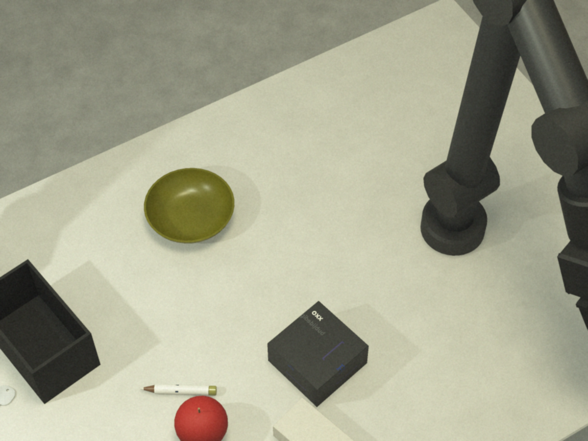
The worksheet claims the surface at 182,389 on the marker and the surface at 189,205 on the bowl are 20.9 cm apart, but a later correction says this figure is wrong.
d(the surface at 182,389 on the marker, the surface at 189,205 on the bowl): 28.9 cm
